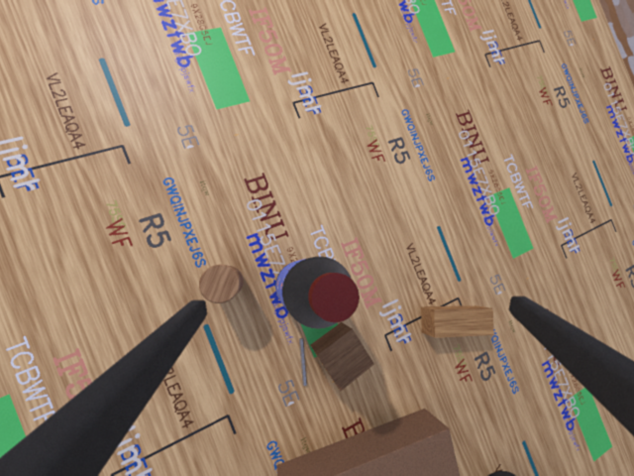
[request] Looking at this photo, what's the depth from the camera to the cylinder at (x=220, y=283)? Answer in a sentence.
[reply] The z-distance from the camera to the cylinder at (x=220, y=283) is 10.9 in.
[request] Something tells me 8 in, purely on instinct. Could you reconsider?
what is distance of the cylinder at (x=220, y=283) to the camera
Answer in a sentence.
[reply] The range from the camera to the cylinder at (x=220, y=283) is 10.9 in.
